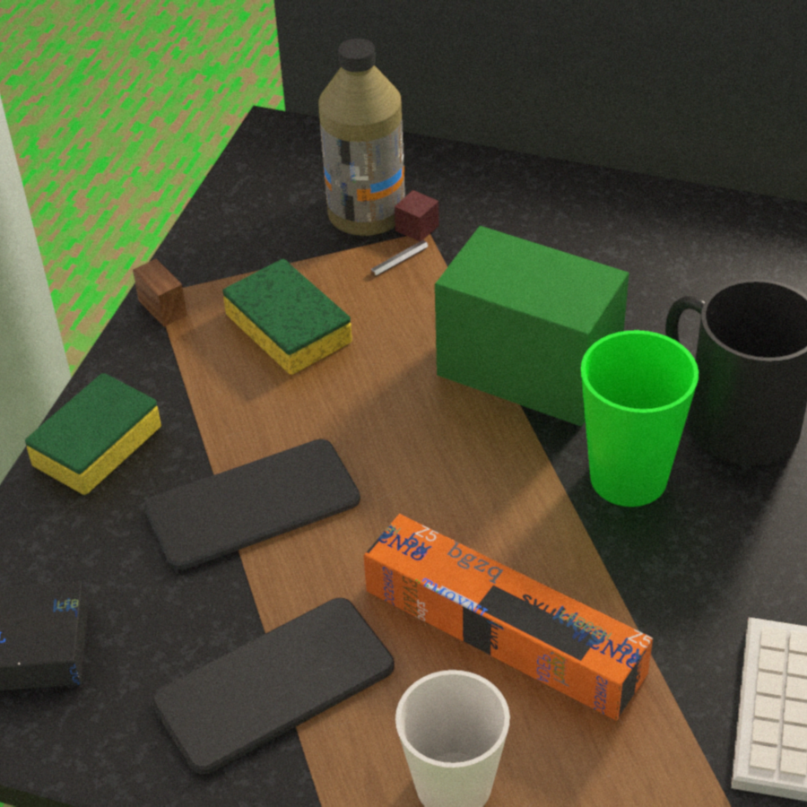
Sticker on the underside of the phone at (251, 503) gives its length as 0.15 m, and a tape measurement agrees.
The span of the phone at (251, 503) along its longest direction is 0.15 m.
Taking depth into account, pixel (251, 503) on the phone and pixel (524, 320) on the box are 0.24 m apart.
